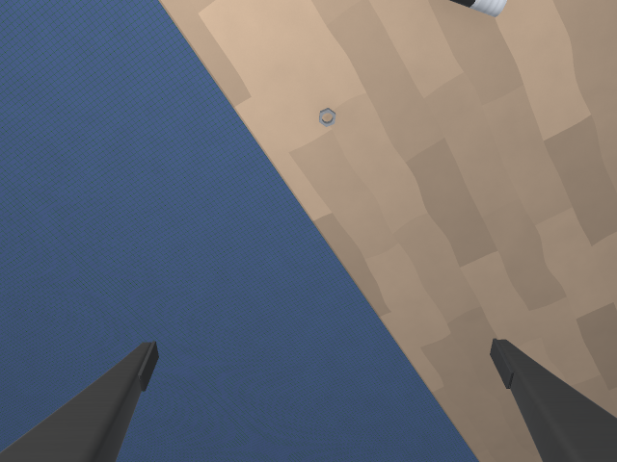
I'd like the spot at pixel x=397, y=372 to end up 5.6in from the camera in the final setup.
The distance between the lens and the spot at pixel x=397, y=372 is 64.4in.
